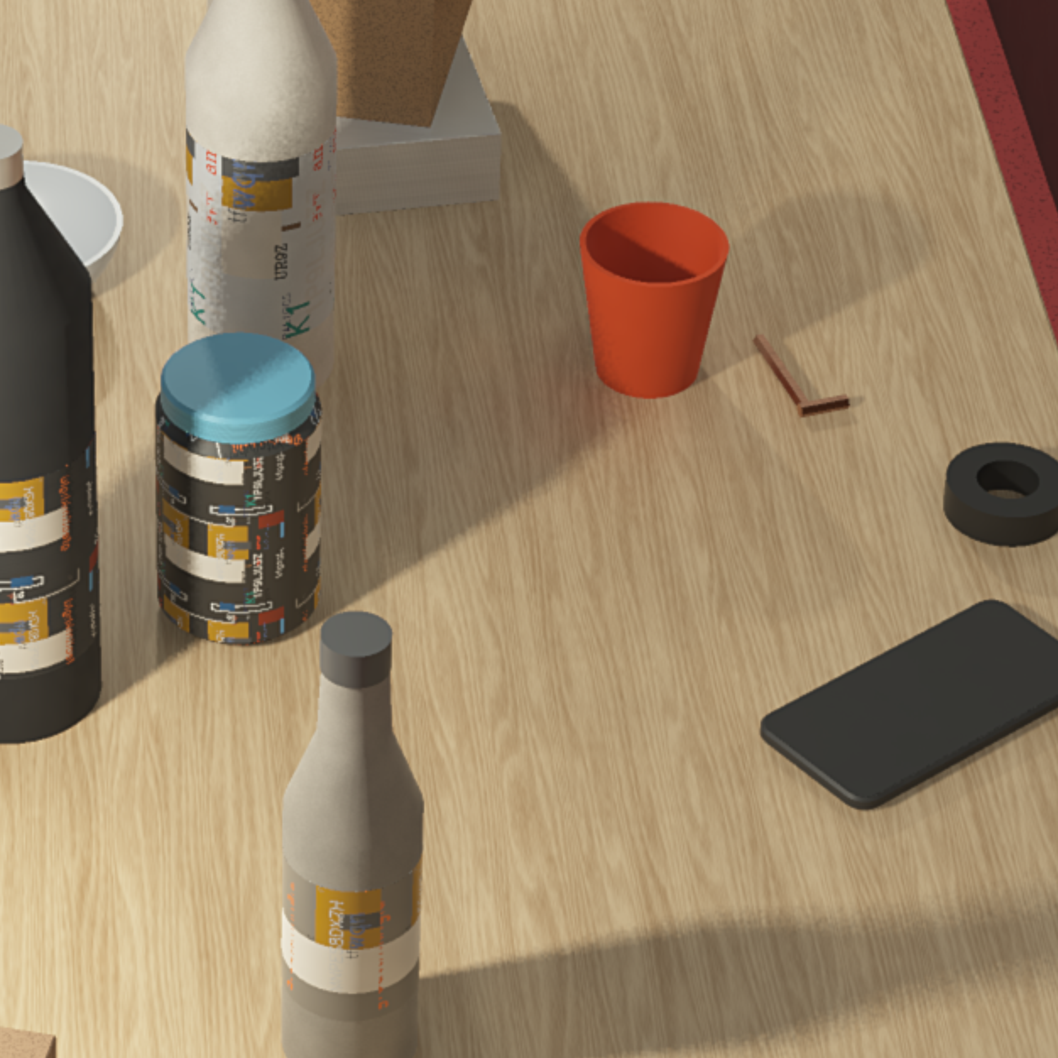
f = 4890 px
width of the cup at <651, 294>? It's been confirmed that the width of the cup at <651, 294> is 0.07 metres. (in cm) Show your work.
Real span = 7.0 cm (from the question)
No estimate is needed, so the answer is 7.0 cm.
